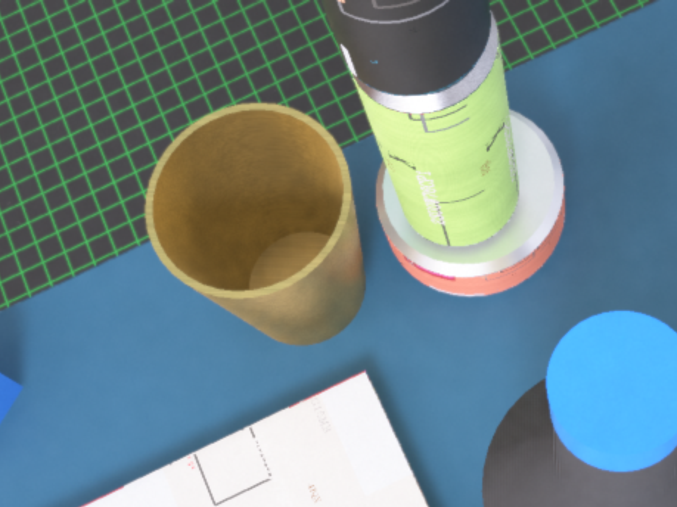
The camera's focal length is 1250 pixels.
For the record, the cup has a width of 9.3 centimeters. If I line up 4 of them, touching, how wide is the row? 37.2 centimeters.
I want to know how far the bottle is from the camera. 31.9 centimeters.
